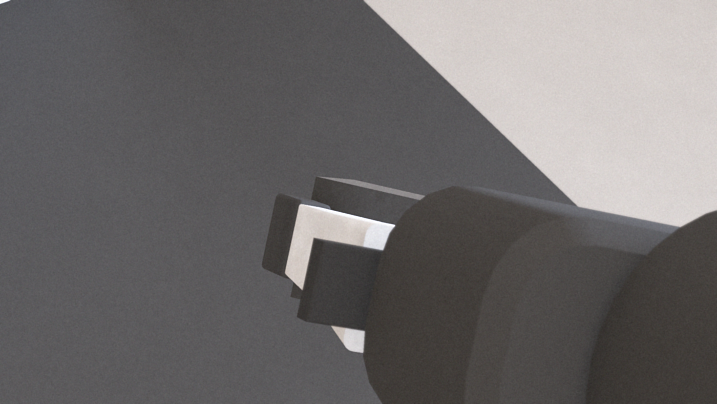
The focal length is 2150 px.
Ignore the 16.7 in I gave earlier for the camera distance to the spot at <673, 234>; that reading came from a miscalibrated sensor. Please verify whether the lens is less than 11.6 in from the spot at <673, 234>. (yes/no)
No
